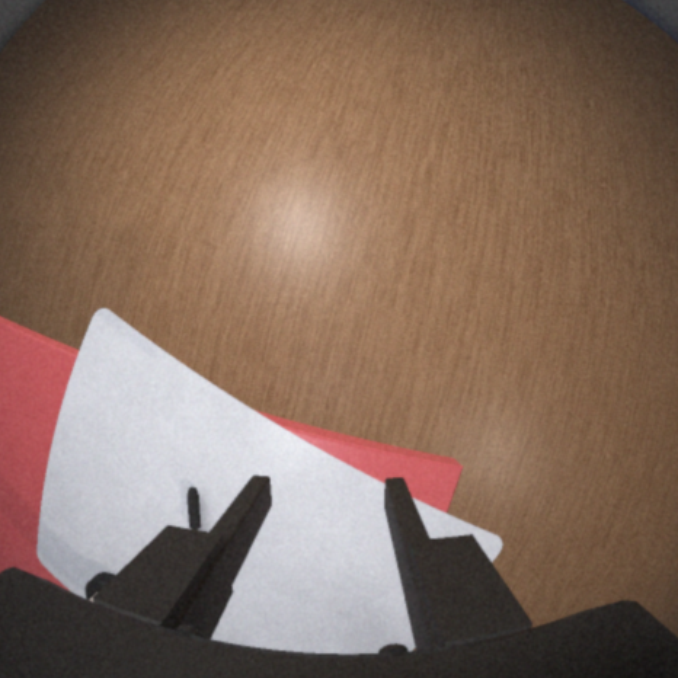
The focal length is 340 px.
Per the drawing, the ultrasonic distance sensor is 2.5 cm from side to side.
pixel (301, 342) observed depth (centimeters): 107.8
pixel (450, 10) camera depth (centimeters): 115.1
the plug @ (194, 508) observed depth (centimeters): 22.6
